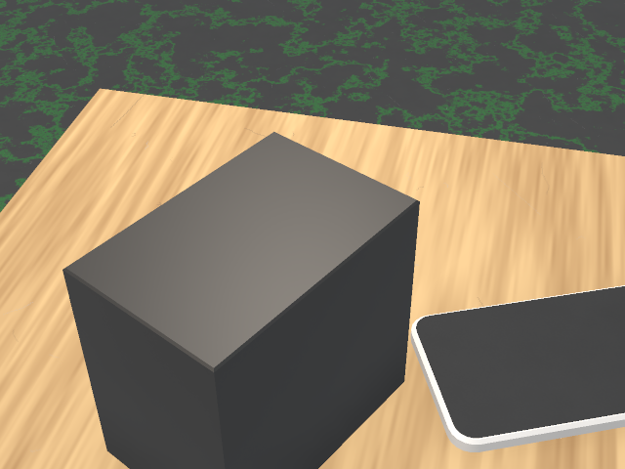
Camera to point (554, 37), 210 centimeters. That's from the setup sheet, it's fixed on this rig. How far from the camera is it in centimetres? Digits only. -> 210
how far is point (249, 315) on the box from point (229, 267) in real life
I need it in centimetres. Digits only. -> 2.4
